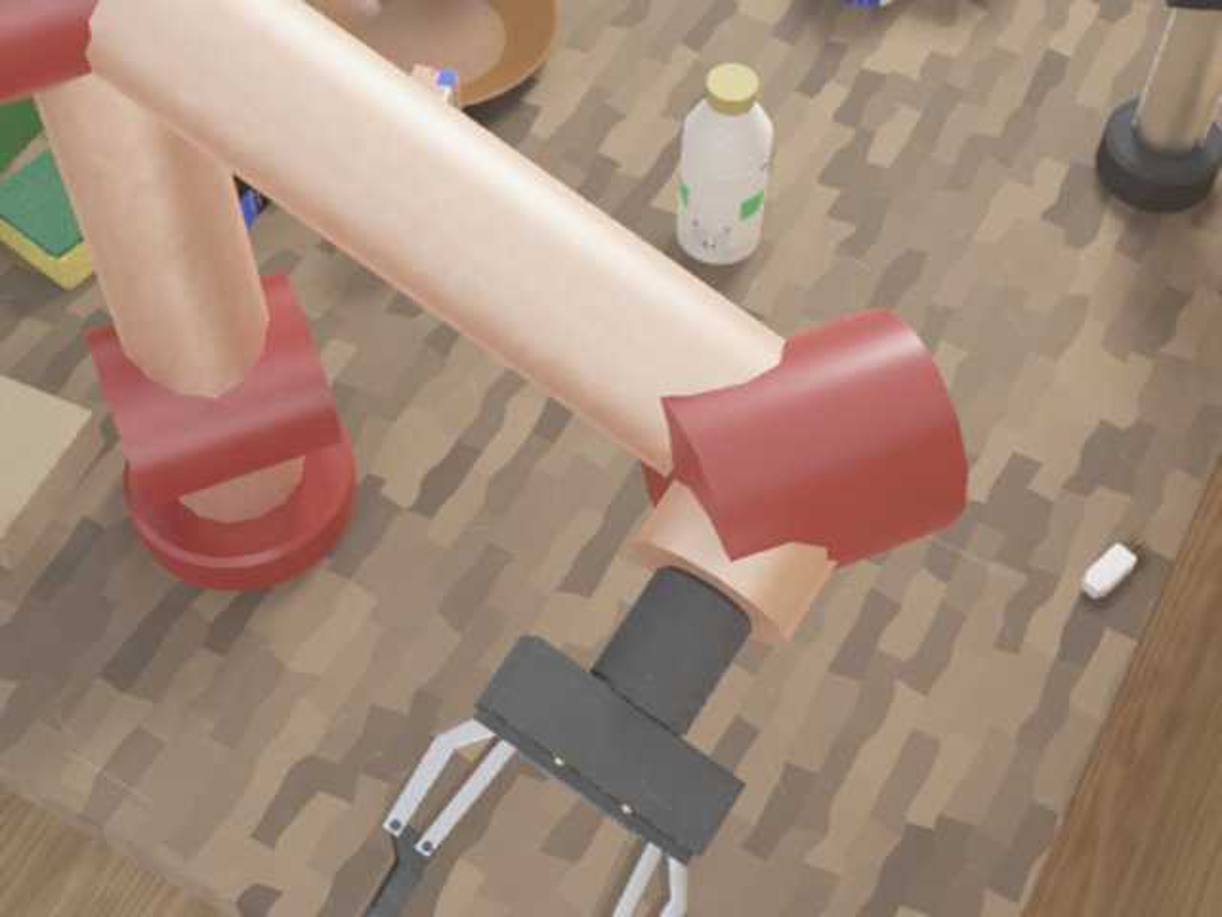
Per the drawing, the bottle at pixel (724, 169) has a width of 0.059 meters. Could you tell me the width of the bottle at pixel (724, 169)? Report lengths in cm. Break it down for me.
True span ≈ 5.9 cm (from the question)
Answer: 5.9 cm
